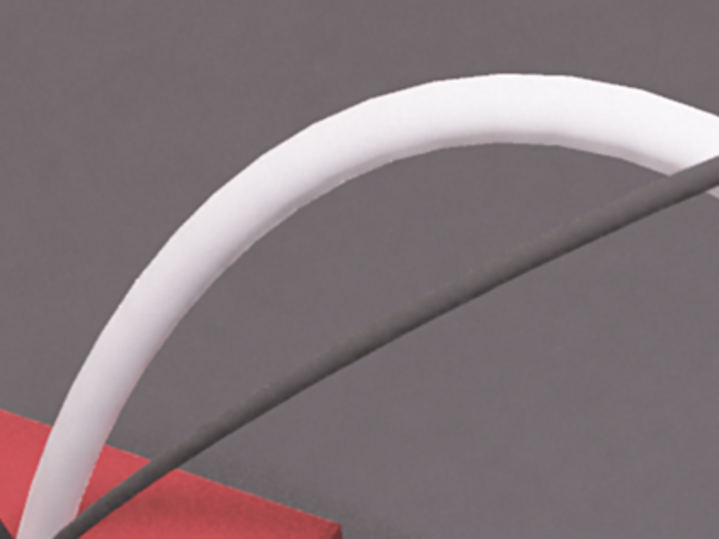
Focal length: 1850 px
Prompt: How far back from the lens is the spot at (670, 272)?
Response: 57 cm

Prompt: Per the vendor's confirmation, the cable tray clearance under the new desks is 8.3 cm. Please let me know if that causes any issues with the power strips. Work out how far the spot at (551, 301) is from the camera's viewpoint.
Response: 56.4 cm

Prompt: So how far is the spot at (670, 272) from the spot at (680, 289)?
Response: 0.9 cm

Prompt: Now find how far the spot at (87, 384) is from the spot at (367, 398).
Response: 16.7 cm

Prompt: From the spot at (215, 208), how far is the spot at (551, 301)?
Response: 23.9 cm

